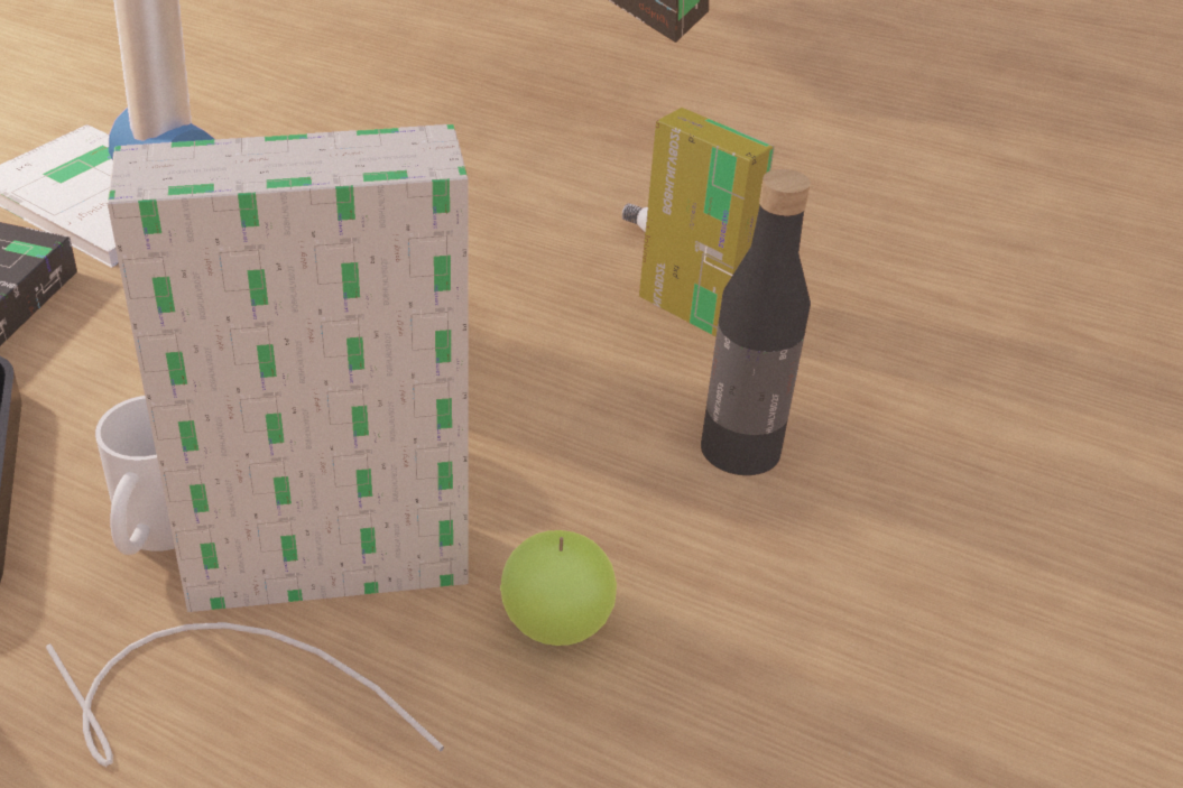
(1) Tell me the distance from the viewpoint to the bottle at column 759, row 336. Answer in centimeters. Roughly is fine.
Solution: 92
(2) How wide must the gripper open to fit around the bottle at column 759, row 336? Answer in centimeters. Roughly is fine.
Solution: 6
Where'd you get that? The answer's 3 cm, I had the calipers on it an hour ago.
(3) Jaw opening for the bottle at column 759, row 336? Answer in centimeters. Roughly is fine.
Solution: 3
